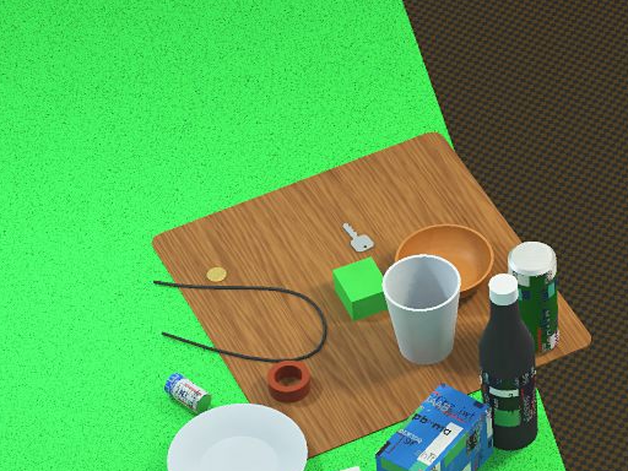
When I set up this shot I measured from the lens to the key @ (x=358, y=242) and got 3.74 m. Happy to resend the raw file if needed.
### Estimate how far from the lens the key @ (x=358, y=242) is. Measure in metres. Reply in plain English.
The depth of the key @ (x=358, y=242) is 3.74 m.

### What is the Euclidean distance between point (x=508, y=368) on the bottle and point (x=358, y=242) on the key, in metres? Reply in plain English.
Going straight from point (x=508, y=368) on the bottle to point (x=358, y=242) on the key covers 0.39 m.

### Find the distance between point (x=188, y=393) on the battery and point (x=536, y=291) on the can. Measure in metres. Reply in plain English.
The vector from point (x=188, y=393) on the battery to point (x=536, y=291) on the can has a length of 0.4 m.

